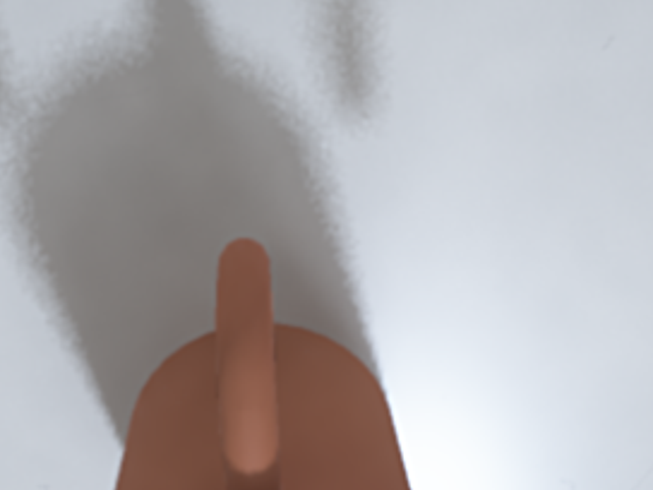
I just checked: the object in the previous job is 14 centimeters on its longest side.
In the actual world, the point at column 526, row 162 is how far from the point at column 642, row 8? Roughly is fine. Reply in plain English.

Estimated: 4 centimeters.

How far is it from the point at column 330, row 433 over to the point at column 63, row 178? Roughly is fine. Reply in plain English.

About 9 centimeters, straight-line.

